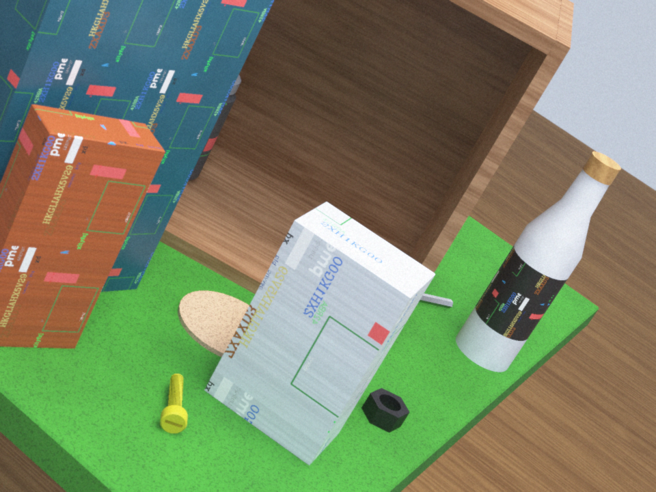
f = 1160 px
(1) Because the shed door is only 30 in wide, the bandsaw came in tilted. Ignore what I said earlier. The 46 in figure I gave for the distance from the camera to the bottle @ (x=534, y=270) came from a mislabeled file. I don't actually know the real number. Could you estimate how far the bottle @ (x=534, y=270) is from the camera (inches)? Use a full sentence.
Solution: The camera sees the bottle @ (x=534, y=270) at a depth of 42.9 in.
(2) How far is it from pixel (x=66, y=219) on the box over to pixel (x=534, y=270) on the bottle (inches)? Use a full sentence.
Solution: The Euclidean distance from pixel (x=66, y=219) on the box to pixel (x=534, y=270) on the bottle measures 19 in.
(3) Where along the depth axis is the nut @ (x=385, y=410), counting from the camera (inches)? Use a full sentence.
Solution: The depth of the nut @ (x=385, y=410) is 37.5 in.
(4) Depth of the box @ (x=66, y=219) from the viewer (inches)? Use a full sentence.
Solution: The distance between the lens and the box @ (x=66, y=219) is 30.6 in.
